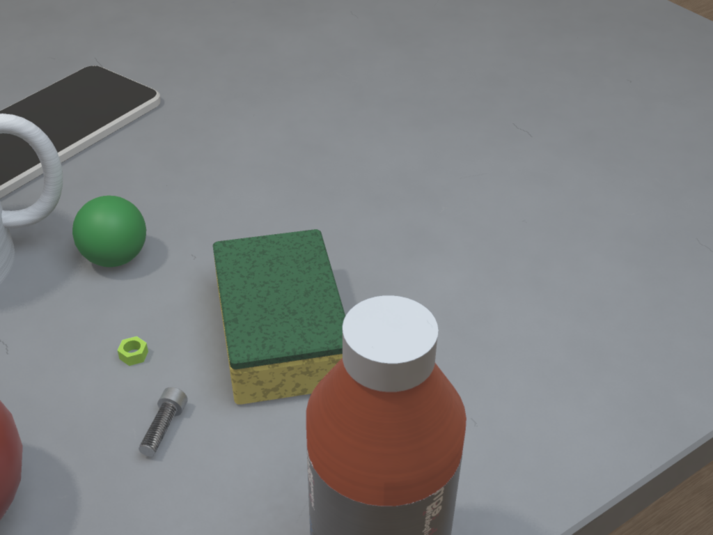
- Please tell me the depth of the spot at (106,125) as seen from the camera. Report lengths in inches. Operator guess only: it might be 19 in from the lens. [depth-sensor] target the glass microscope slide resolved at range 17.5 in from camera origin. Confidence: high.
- Approximately 24 in.
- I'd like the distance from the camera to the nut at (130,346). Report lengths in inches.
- Roughly 18.2 in.
